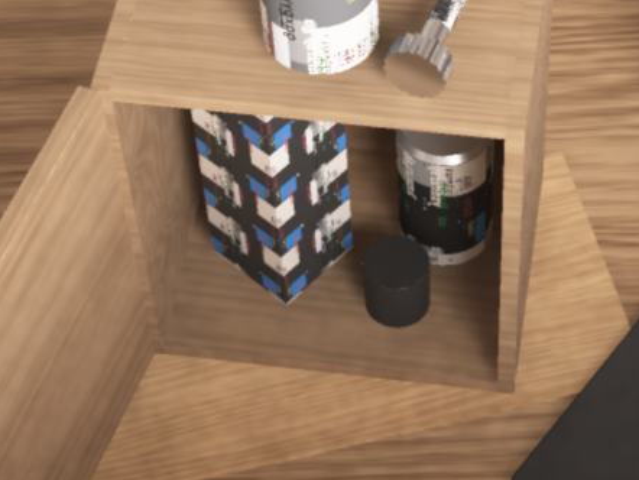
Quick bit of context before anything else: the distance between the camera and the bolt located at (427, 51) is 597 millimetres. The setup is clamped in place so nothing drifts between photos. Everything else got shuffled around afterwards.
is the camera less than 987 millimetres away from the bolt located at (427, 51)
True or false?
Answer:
true
